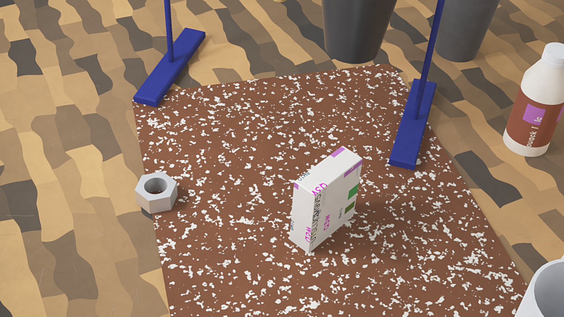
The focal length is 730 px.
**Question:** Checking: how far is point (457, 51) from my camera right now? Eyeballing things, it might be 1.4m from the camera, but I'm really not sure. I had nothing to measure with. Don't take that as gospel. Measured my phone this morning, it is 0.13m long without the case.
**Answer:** Looks like 0.978m.

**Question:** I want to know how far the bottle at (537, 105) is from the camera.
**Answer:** The camera is 0.811m from the bottle at (537, 105).

